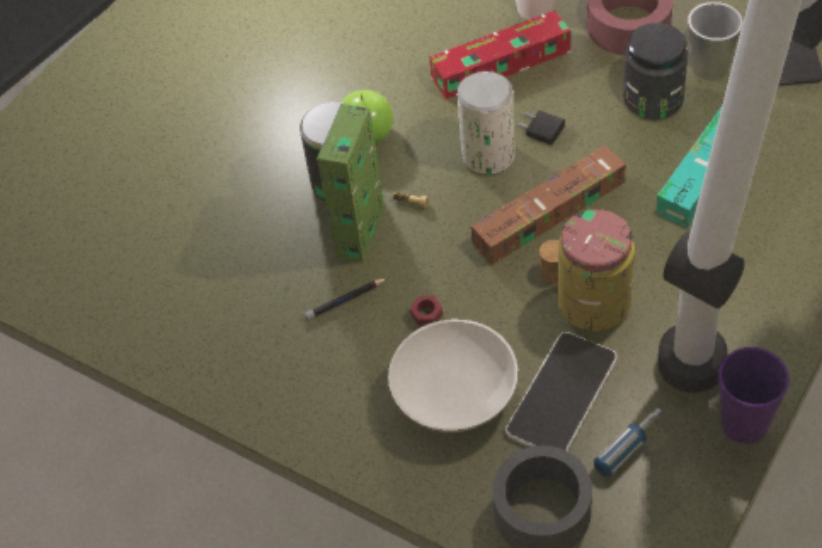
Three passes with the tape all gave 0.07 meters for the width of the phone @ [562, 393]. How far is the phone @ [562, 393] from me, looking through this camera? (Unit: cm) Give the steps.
Actual span = 7.0 cm (from the question)
Edges: (535, 380), (589, 409)
Span in pixels = sqrt((589 - 535)**2 + (409 - 380)**2) = 61 px
Focal length ~ 1460 px
Distance = focal length * actual span / span in pixels = 1460 * 7.0 / 61 = 167.5 cm
